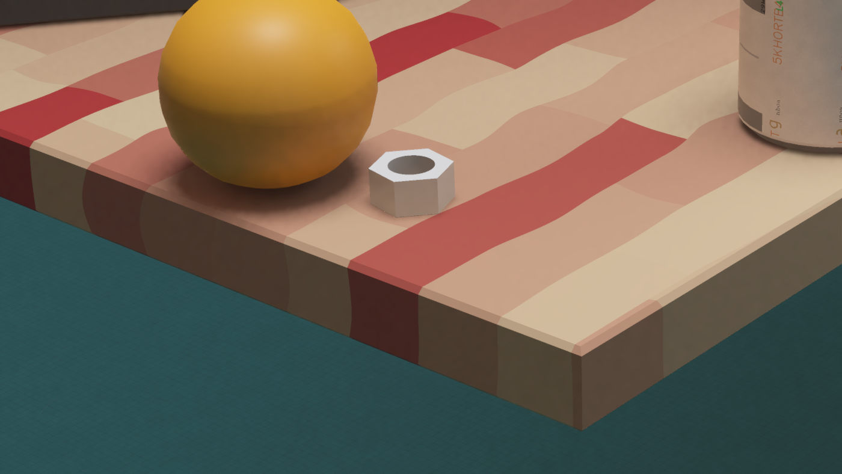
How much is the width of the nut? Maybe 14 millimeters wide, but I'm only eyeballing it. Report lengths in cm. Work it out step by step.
Distance ≈ 80.3 cm
Edge pixels: (369, 186), (454, 179)
Apparent size = √((454 − 369)² + (186 − 179)²) = 85 px
Focal length ≈ 2340 px
Physical size = distance × apparent size ÷ focal length = 80.3 × 85 ÷ 2340 = 2.9 cm
